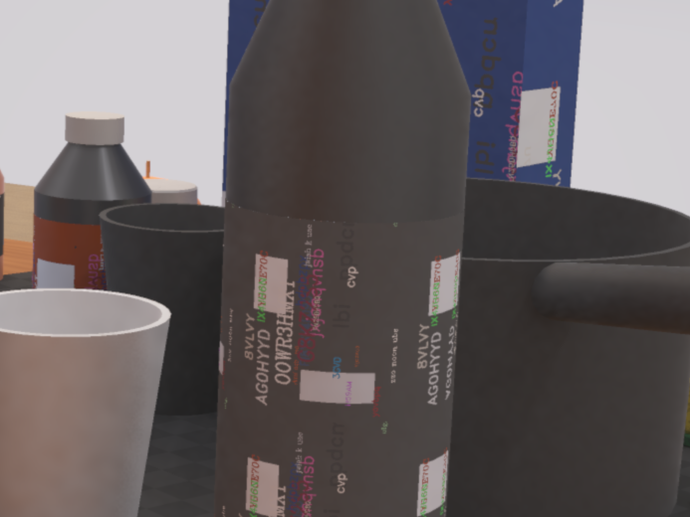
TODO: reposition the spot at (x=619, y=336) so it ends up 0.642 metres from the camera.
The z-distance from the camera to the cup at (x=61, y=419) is 0.686 metres.
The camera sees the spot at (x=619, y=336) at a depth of 0.742 metres.
